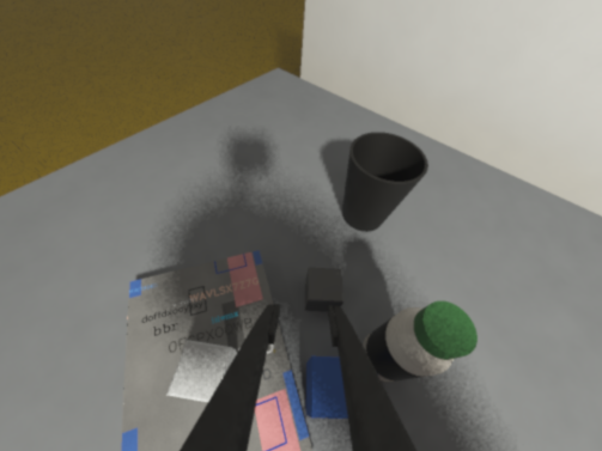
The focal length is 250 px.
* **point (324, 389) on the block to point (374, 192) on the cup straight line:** 16.9cm
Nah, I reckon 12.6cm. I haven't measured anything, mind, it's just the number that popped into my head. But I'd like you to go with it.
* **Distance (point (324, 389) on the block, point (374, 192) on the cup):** 16.9cm
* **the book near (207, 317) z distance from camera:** 22.1cm
